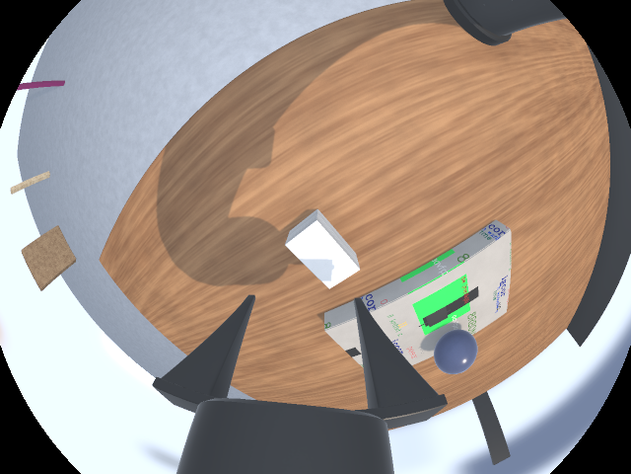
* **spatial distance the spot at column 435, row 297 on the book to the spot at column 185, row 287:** 0.317 m
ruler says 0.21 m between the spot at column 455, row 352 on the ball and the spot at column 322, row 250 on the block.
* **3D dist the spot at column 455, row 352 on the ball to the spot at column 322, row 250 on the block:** 0.21 m
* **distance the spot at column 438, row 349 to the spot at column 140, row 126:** 1.566 m
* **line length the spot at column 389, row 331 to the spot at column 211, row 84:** 1.173 m
